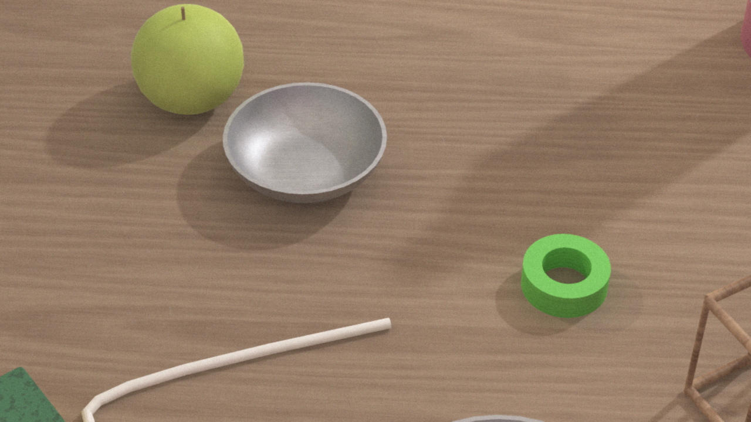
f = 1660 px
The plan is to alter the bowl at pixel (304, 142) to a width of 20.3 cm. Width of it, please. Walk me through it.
Distance: about 113.4 cm
Edges: (223, 143), (385, 143)
Size in the image = 385 - 223 = 162 px
Actual size = distance * size in the image / focal length = 113.4 * 162 / 1660 = 11.1 cm
